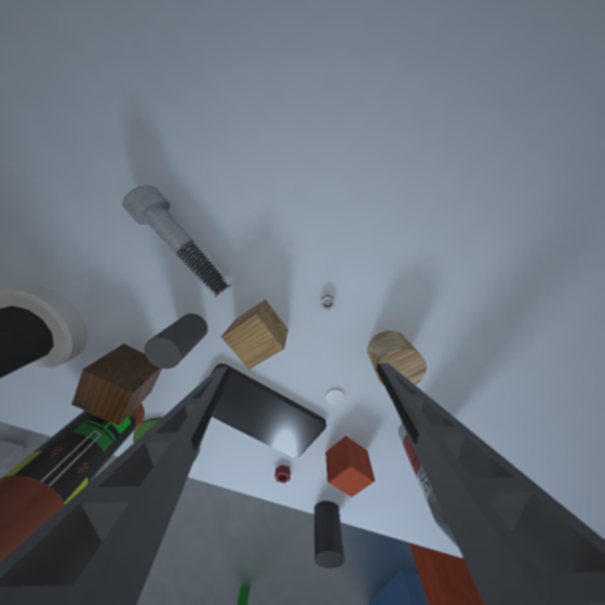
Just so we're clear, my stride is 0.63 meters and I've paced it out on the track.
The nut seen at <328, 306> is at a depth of 0.22 meters.
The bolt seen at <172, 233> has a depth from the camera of 0.19 meters.
